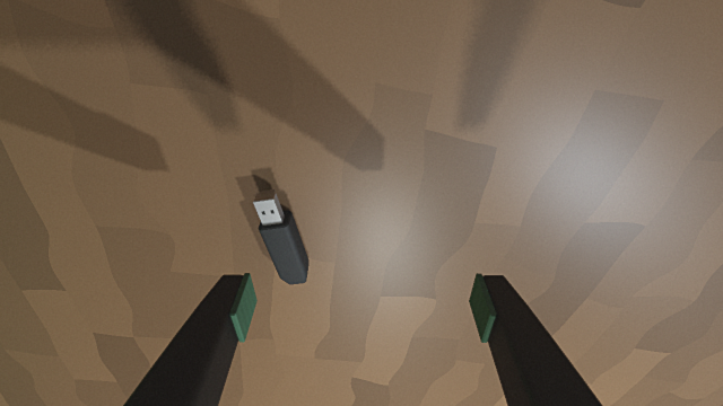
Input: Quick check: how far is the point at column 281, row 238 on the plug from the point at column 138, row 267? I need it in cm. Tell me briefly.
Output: Estimated: 8 cm.
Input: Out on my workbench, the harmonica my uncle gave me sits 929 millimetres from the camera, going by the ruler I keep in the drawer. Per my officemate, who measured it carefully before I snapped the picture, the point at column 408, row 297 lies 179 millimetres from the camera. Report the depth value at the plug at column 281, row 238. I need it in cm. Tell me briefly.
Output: 14.1 cm from the camera.
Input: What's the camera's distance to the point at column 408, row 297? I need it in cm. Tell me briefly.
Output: Depth: 17.9 cm.
